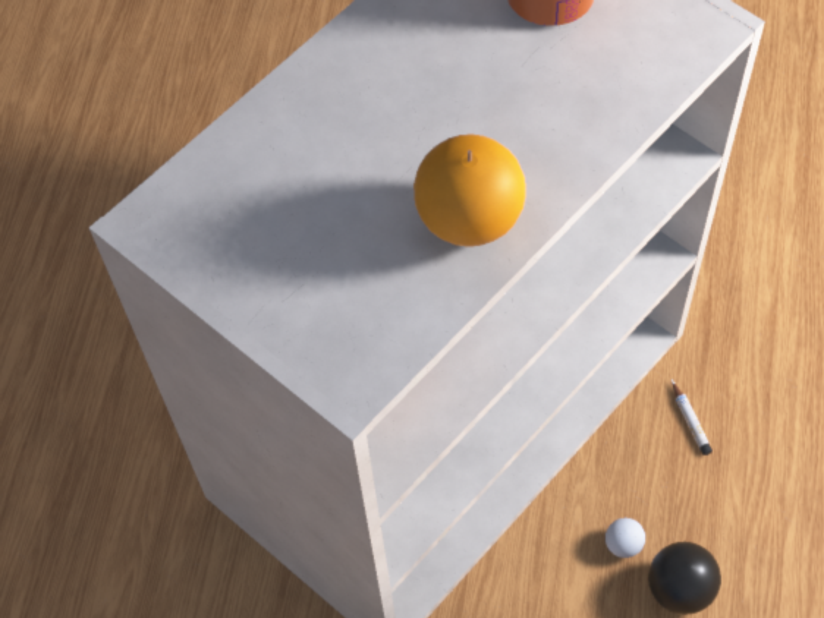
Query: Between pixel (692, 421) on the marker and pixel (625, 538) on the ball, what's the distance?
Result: 0.16m
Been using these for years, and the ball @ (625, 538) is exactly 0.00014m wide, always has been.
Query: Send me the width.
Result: That 0.00014m doesn't fit this picture. I'd estimate 0.04m.
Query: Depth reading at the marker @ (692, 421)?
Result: 1.53m
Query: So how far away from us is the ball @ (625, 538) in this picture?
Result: 1.44m
